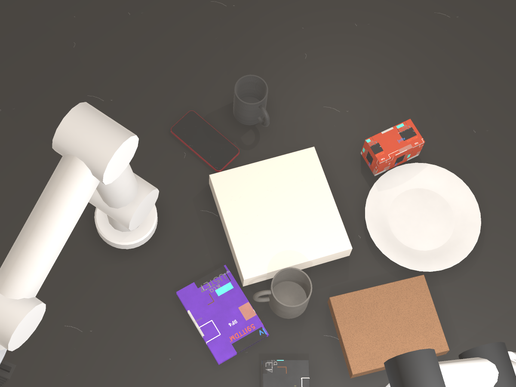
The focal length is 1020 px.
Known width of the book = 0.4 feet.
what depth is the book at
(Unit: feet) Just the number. 7.1
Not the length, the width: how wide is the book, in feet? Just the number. 0.4
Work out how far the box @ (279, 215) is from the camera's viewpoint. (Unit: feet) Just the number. 7.2
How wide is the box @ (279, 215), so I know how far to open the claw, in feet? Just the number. 0.8
